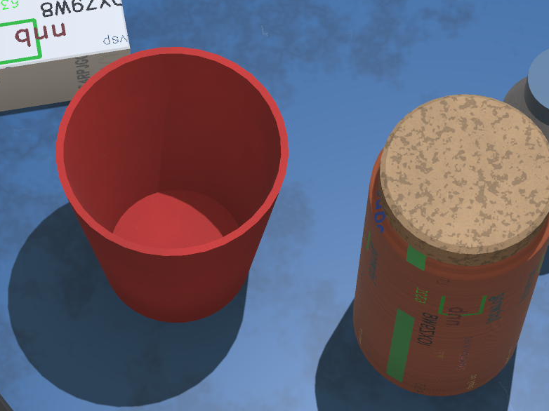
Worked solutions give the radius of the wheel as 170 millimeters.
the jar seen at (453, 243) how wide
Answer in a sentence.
The true width of the jar seen at (453, 243) is 69 millimeters.
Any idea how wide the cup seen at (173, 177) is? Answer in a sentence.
In reality, the cup seen at (173, 177) is 90 millimeters wide.
